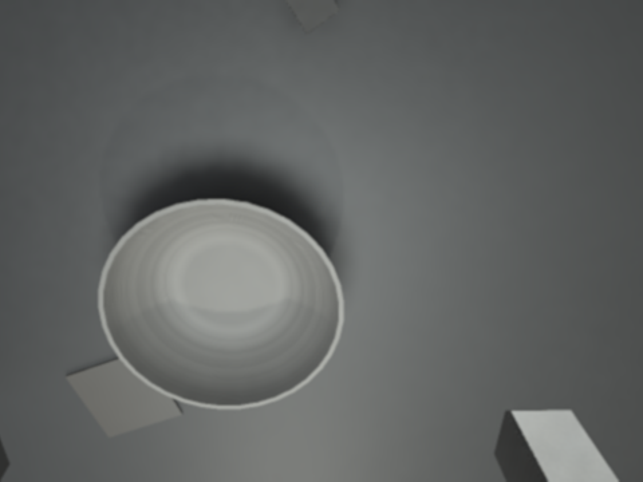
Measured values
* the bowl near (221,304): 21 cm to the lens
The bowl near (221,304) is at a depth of 21 cm.
